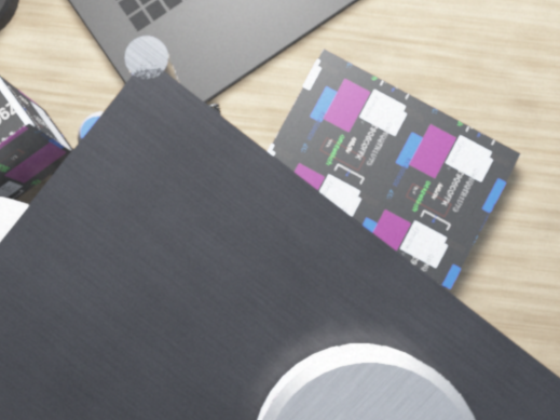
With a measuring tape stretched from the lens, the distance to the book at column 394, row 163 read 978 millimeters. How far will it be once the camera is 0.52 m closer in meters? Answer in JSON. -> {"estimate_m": 0.458}
